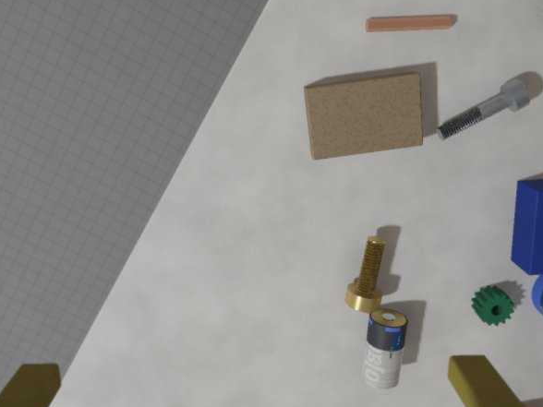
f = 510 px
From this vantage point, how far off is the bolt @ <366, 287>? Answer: 428 mm.
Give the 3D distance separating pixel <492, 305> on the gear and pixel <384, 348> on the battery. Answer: 101 mm.
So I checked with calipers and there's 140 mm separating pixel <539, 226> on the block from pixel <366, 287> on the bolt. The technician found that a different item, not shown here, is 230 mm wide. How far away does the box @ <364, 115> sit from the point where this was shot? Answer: 377 mm.
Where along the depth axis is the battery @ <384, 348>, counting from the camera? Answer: 421 mm.
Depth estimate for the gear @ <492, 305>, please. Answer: 428 mm.
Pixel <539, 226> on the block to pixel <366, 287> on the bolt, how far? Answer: 140 mm.
